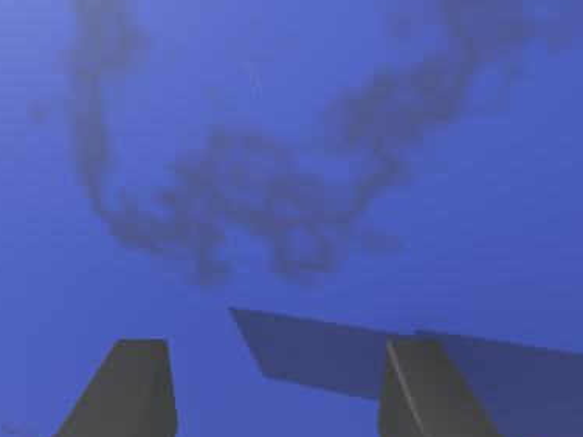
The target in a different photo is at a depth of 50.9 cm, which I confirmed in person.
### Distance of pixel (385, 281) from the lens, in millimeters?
81 millimetres

